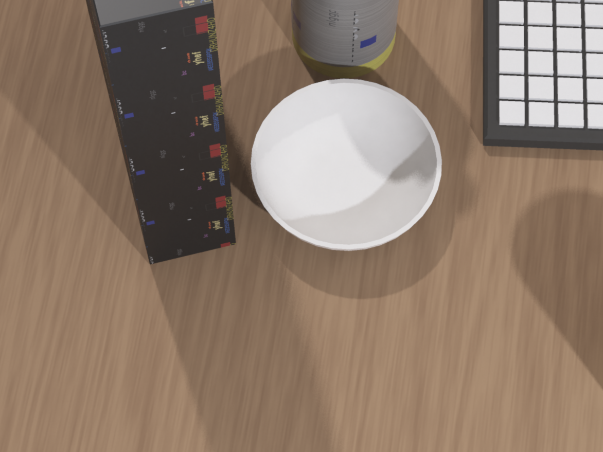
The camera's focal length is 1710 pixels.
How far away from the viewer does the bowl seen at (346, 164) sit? 1105 millimetres
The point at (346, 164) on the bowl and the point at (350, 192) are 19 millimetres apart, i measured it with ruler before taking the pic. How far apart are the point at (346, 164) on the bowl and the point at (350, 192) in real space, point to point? 19 millimetres
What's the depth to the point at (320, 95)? 1027 millimetres
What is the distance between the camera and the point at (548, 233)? 1014 millimetres
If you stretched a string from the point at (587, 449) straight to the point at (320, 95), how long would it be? 261 millimetres
